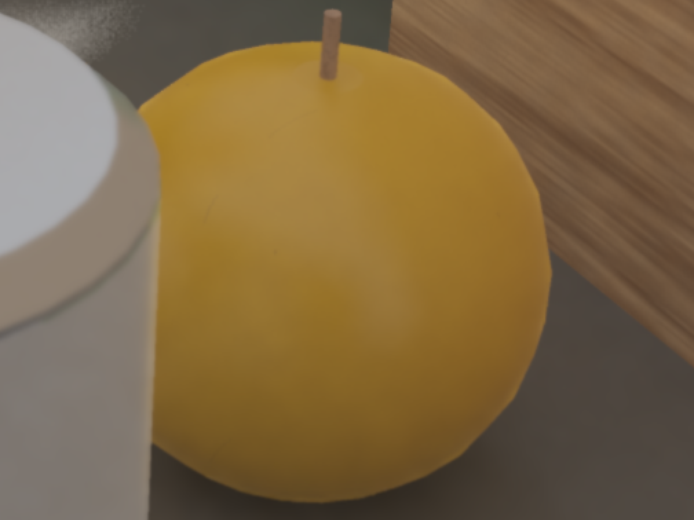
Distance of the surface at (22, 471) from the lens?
20.6 cm from the camera.
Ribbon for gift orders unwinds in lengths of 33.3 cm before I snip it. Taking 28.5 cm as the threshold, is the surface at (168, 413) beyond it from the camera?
Yes.
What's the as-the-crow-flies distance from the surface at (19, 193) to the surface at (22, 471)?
About 2.4 cm apart.
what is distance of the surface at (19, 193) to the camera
20.7 cm from the camera.
